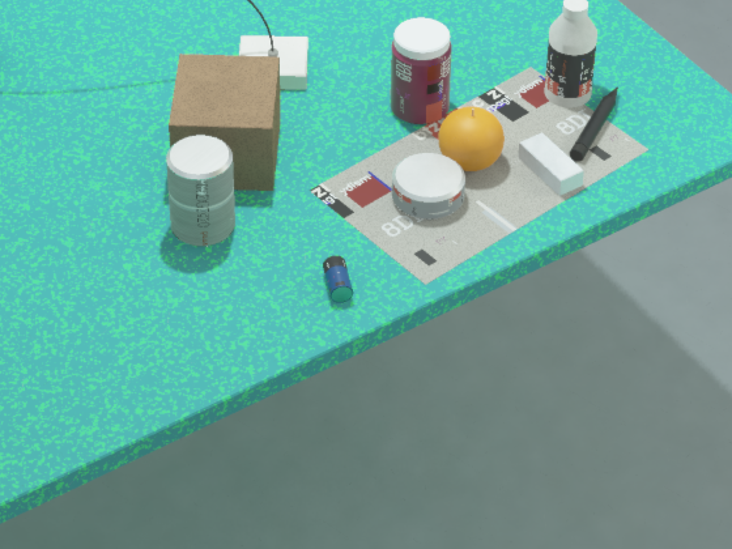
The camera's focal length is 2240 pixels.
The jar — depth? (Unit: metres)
Roughly 2.66 m.

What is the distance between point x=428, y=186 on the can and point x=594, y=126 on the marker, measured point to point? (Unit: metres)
Approximately 0.24 m.

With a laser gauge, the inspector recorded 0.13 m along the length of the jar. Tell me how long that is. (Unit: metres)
It's 0.13 m long.

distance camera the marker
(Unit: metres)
The depth is 2.76 m.

